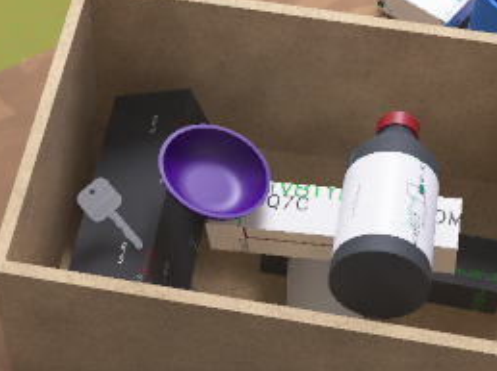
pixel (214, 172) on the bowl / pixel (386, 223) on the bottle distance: 6.6 in
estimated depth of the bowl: 36.5 in
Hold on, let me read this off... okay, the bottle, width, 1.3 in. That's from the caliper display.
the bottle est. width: 1.3 in
